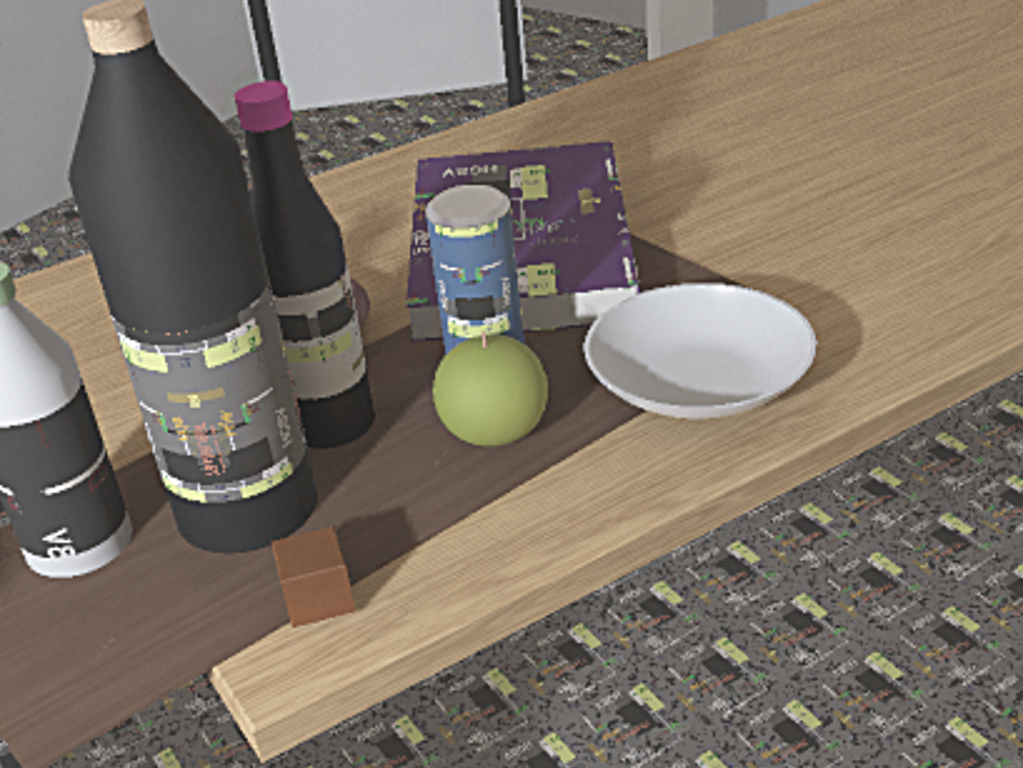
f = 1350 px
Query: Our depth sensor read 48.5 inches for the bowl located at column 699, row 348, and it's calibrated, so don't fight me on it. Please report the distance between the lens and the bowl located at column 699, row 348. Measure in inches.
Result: 48.5 inches.
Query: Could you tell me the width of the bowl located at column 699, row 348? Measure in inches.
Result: Around 7.8 inches.
